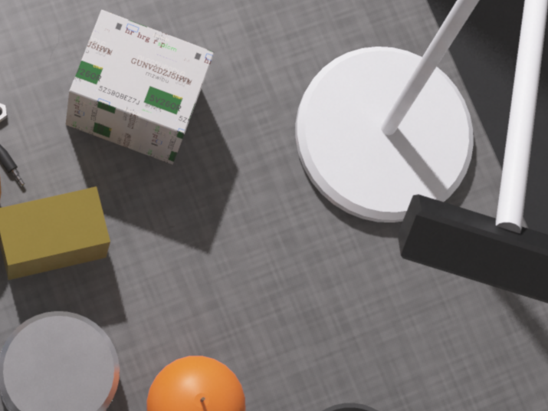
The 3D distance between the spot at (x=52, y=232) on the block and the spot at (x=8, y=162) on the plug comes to 8.3 cm.
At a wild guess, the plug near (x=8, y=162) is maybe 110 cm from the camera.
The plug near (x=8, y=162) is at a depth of 108.5 cm.
